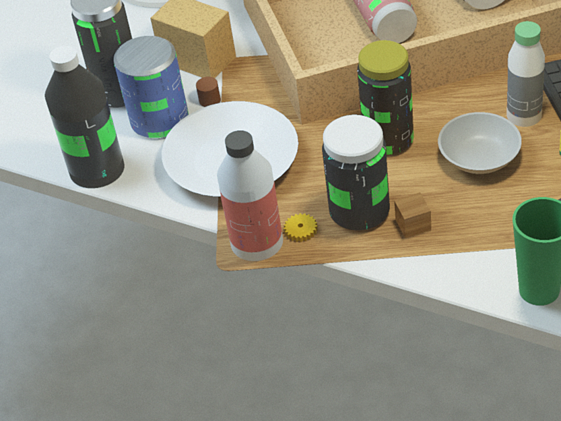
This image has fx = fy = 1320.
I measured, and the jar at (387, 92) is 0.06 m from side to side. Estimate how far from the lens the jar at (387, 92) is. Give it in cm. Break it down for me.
Real size: about 6.0 cm (from the question)
Opposite edges: (360, 99), (411, 95)
Apparent size = sqrt((411 - 360)^2 + (99 - 95)^2) = 51 px
Depth = focal length * real size / apparent size = 1320 * 6.0 / 51 = 155.3 cm
